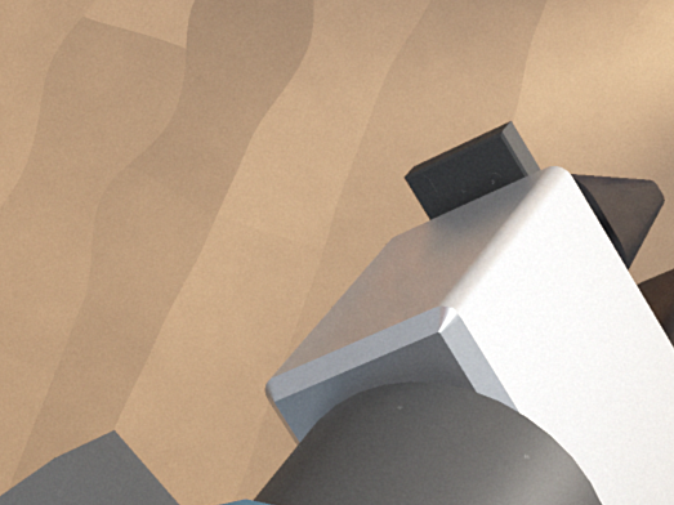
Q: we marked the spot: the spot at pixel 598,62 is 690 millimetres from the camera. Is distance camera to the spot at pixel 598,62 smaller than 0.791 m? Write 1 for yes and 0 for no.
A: 1
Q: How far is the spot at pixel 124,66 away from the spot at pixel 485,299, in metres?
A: 0.356
